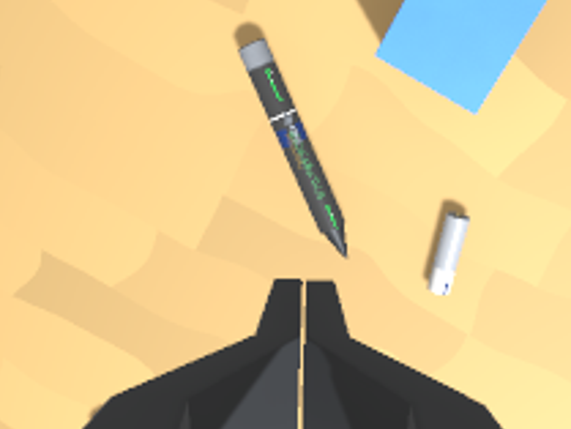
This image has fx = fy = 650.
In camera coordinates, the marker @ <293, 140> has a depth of 0.388 m.
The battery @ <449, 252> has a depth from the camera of 0.386 m.
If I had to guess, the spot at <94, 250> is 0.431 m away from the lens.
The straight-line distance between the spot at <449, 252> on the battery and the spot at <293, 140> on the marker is 0.114 m.
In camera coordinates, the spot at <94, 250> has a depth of 0.457 m.
